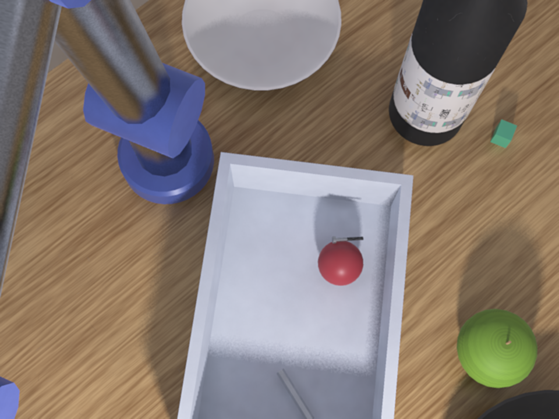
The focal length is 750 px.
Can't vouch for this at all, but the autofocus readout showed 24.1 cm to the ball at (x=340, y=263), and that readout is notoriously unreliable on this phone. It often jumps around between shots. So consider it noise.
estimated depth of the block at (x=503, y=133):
84.7 cm.
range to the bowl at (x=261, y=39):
90.2 cm.
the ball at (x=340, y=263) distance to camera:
77.3 cm.
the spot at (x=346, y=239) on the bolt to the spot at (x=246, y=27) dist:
29.9 cm.
